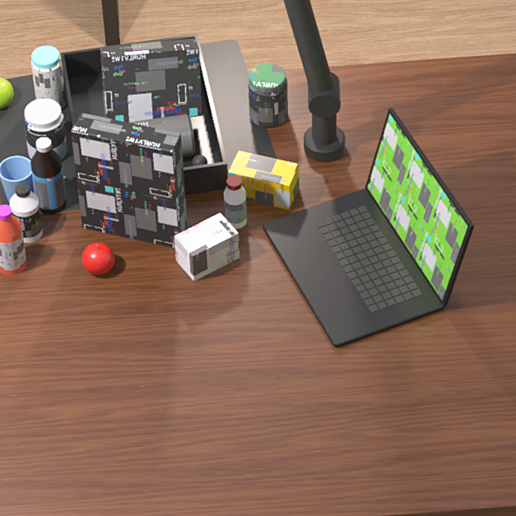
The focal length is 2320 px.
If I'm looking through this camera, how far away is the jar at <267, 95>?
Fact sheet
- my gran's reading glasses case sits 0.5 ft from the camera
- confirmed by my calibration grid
Its depth is about 15.9 ft.
